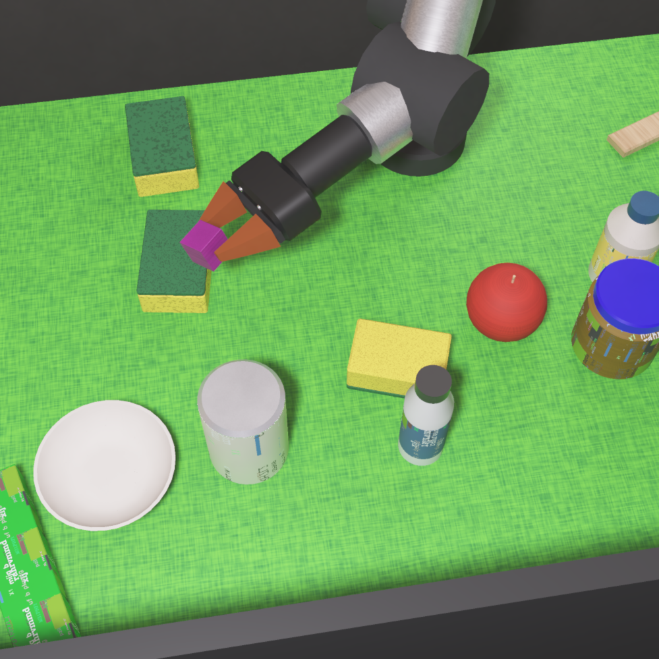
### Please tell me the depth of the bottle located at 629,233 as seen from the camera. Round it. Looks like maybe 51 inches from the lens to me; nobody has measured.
That's 37 inches.

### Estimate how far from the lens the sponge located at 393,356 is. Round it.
Looks like 37 inches.

